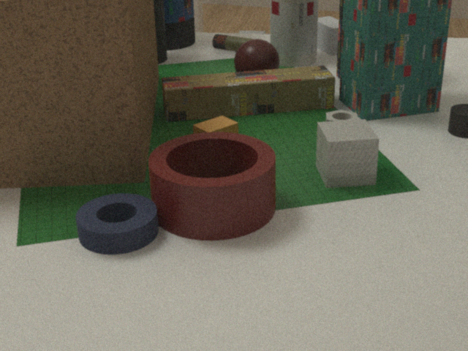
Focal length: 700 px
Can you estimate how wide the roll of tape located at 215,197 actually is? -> approximately 10 cm
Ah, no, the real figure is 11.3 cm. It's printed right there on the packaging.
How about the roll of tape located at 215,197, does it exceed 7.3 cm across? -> yes
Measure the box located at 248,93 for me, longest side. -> approximately 21.7 cm
